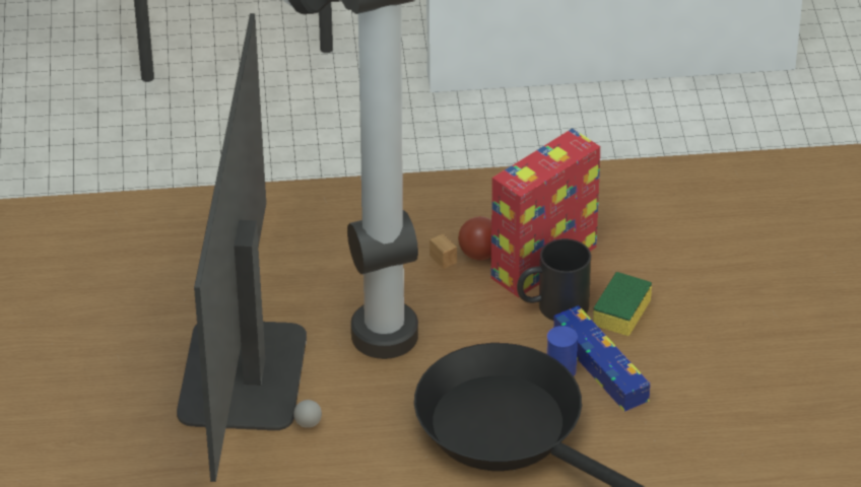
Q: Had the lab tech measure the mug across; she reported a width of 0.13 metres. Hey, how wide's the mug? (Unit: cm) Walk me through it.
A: Real size ≈ 13.0 cm (from the question)
No estimate is needed, so the answer is 13.0 cm.
